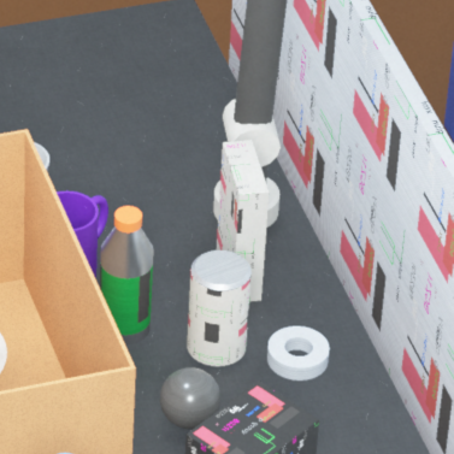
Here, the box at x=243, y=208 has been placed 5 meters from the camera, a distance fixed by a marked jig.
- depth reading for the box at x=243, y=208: 5 meters
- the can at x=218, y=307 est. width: 0.09 meters
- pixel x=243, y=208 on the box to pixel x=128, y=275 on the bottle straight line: 0.21 meters
